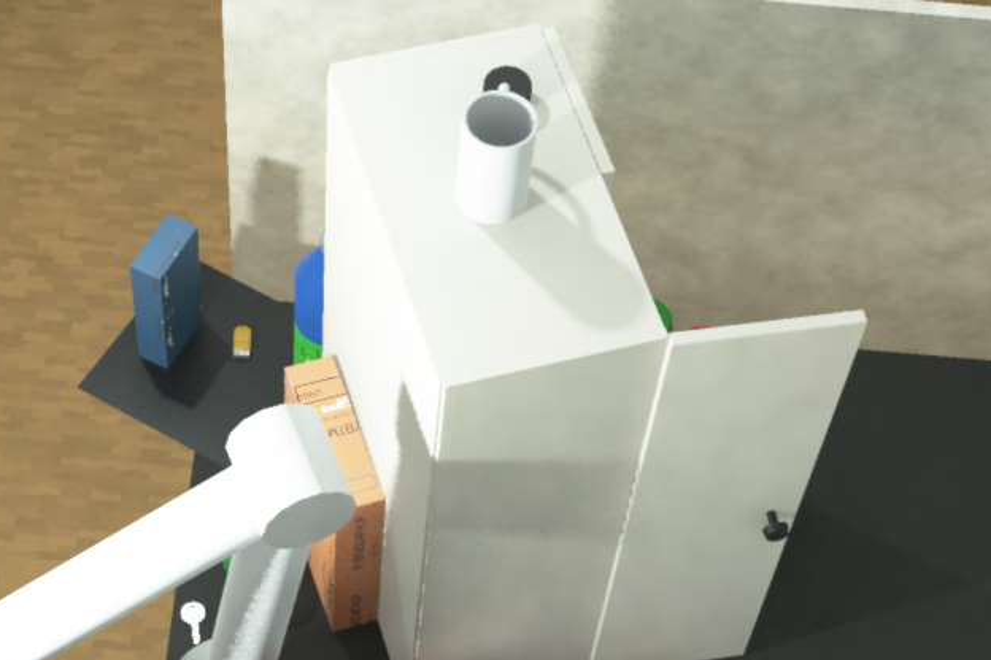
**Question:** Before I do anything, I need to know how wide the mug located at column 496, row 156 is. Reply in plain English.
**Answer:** Edge to edge, the mug located at column 496, row 156 spans 0.2ft.

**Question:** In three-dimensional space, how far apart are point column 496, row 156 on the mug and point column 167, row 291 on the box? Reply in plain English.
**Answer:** The segment joining point column 496, row 156 on the mug and point column 167, row 291 on the box has a length of 2.6ft.

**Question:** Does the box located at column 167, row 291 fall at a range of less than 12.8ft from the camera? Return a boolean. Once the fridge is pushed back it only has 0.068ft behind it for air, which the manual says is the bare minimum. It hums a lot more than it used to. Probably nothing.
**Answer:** true

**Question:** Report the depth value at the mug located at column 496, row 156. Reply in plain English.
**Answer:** The mug located at column 496, row 156 is at a depth of 6.9ft.

